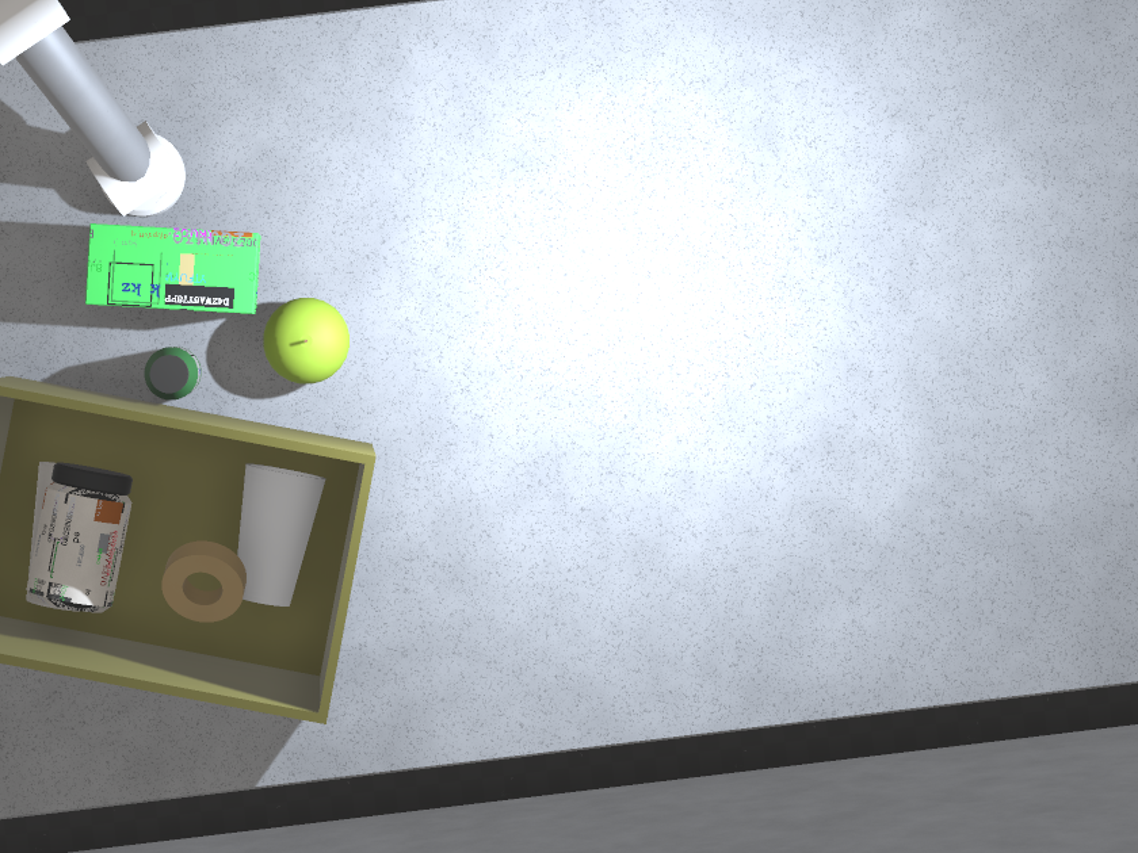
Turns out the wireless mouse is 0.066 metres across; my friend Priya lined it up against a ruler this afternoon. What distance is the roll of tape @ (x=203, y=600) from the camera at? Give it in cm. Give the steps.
Real size: about 6.4 cm
Edges: (164, 571), (243, 591)
Size in the image = sqrt((243 - 164)^2 + (591 - 571)^2) = 81 px
Focal length: about 2790 px
Depth = focal length * real size / size in the image = 2790 * 6.4 / 81 = 220.4 cm
